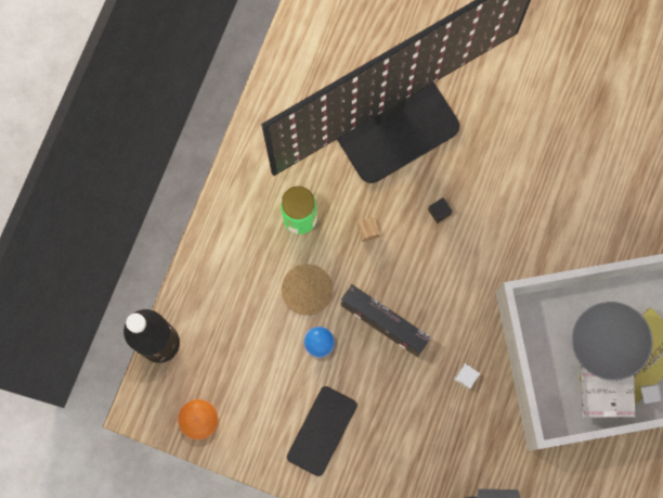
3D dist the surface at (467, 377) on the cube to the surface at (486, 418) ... 9cm.
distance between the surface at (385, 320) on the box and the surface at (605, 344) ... 40cm.
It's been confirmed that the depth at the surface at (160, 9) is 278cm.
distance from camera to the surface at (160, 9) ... 278cm.
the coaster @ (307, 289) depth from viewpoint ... 246cm.
